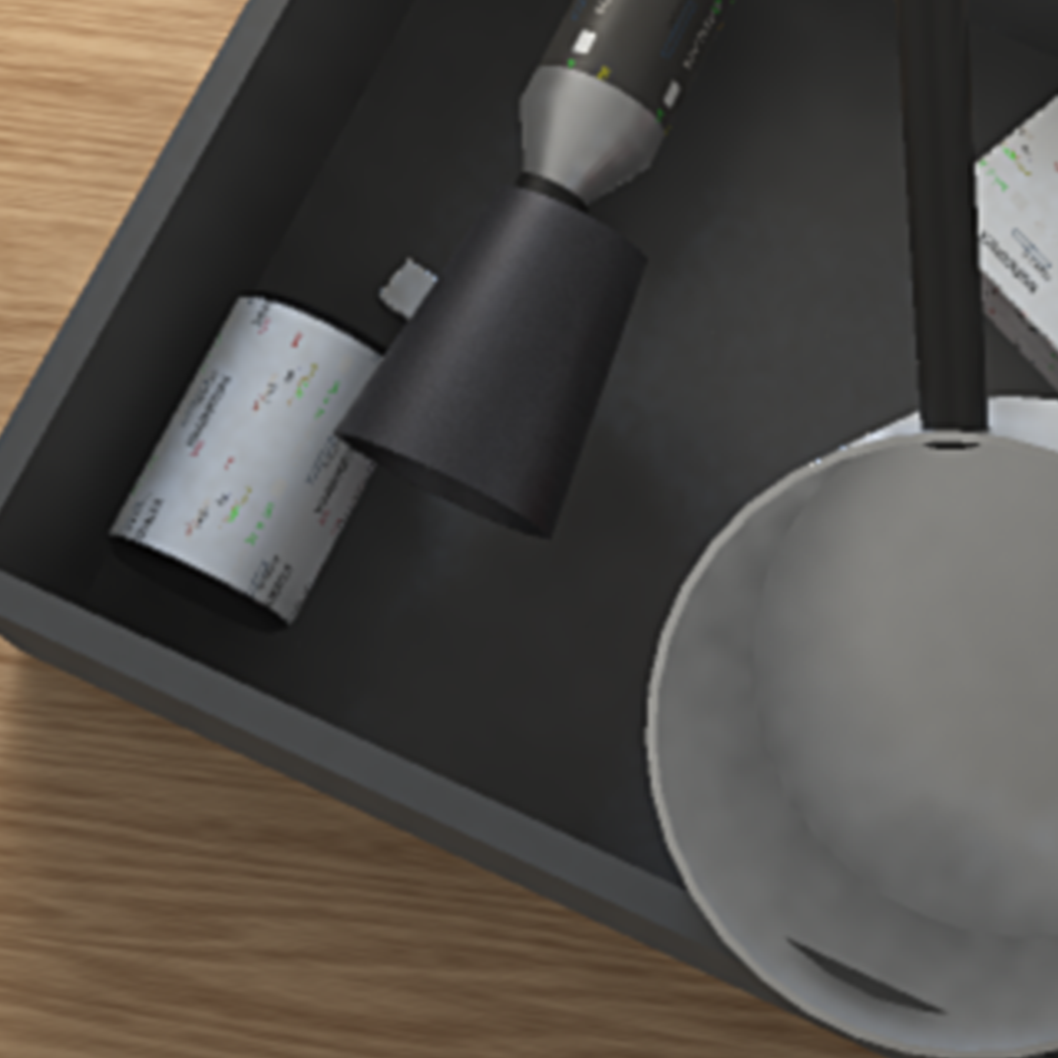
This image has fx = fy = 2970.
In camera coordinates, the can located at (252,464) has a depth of 42 inches.
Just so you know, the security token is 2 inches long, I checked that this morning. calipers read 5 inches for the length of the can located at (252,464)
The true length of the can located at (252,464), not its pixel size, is 5 inches.
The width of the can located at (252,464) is 3 inches.
